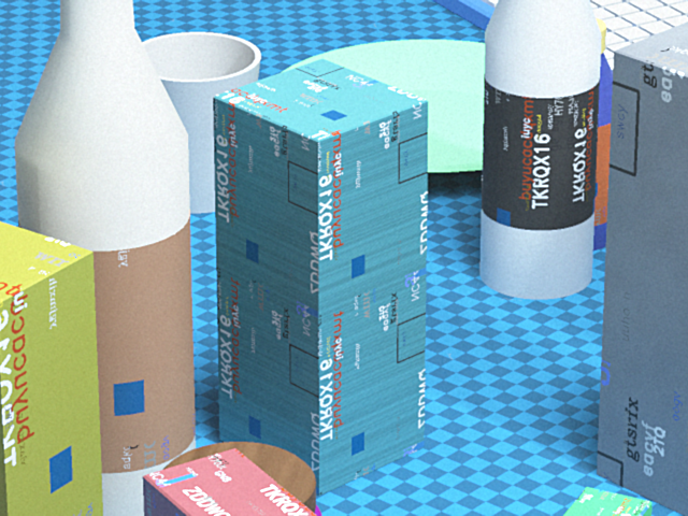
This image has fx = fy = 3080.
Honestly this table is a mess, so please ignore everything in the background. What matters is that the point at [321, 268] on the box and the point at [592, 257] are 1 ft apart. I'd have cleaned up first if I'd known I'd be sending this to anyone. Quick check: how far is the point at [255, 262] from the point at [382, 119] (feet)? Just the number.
0.3

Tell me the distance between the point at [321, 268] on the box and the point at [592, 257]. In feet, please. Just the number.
1

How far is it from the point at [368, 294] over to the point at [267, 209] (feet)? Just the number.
0.2

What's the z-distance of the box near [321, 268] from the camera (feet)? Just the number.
4.4

